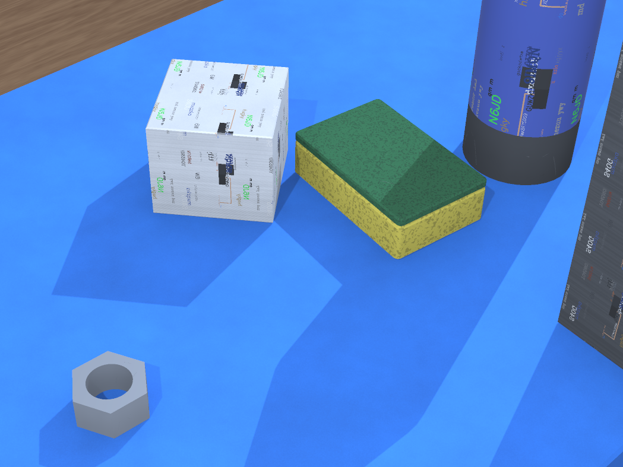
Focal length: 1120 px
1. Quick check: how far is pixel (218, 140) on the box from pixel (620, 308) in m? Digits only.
0.255
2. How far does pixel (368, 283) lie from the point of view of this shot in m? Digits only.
0.682
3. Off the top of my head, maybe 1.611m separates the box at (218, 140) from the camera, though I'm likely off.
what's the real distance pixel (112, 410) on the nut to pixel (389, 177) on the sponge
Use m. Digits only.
0.236
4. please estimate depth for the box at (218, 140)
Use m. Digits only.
0.683
